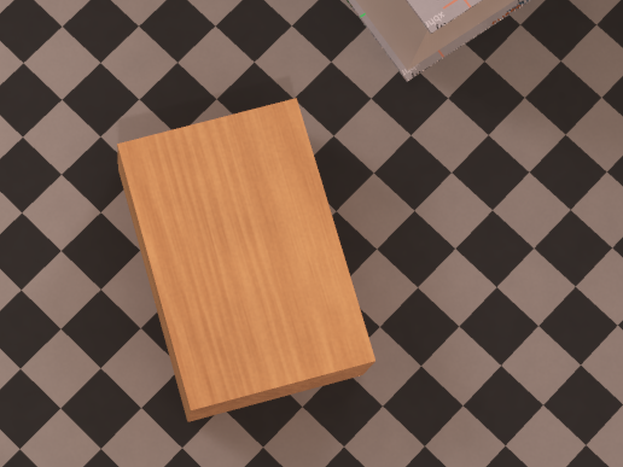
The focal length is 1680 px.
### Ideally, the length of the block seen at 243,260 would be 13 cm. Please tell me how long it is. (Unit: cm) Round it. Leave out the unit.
6

